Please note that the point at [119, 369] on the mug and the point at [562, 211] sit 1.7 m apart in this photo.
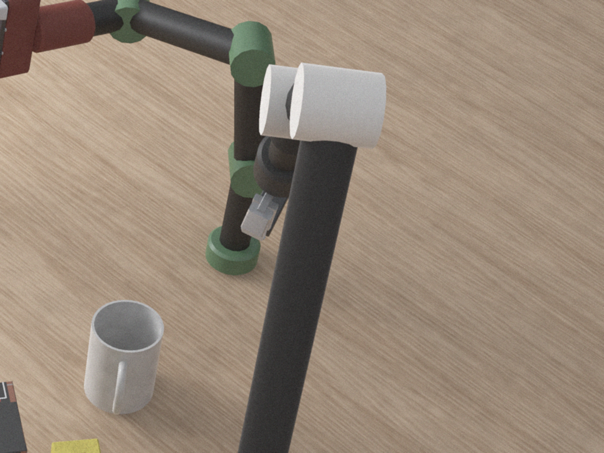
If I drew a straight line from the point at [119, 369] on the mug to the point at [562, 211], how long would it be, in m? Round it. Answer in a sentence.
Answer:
The segment joining the point at [119, 369] on the mug and the point at [562, 211] has a length of 1.7 m.
